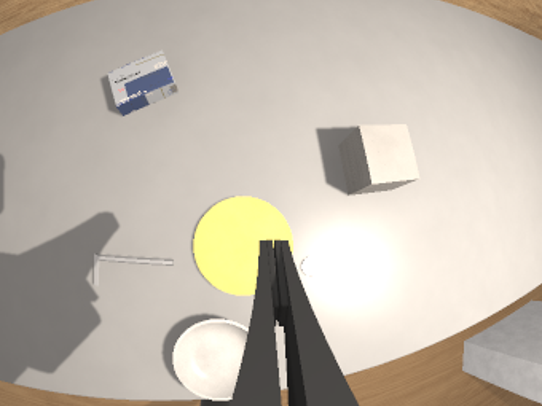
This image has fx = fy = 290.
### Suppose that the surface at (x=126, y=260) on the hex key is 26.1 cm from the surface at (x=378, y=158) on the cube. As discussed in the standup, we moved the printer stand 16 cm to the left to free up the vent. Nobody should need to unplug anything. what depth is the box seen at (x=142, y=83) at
around 26.7 cm

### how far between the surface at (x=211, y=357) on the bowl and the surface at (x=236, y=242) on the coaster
around 12 cm

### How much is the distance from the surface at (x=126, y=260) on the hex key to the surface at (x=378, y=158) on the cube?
26.1 cm

